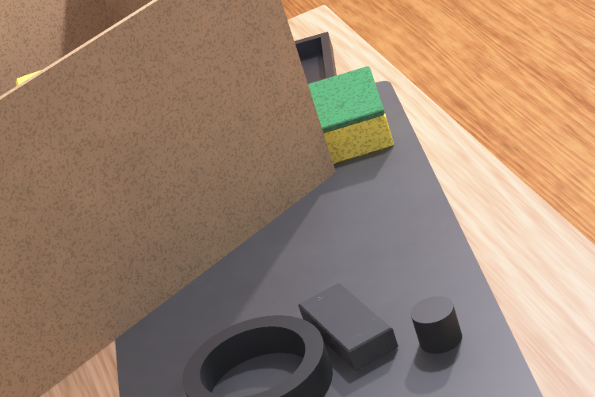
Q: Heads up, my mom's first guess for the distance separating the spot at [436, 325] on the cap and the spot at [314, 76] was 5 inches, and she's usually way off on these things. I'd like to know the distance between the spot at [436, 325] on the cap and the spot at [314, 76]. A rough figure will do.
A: about 18 inches
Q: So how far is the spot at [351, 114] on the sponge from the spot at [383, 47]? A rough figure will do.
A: about 73 inches
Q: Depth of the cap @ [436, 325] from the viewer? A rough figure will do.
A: about 42 inches
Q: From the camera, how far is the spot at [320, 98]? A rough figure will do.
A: about 54 inches
